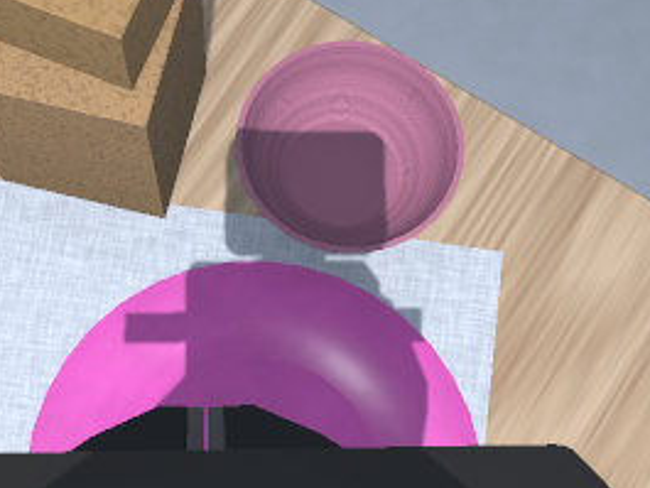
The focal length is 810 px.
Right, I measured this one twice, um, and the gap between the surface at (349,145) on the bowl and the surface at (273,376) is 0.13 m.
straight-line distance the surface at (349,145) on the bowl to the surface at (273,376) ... 0.13 m
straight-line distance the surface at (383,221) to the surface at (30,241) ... 0.182 m
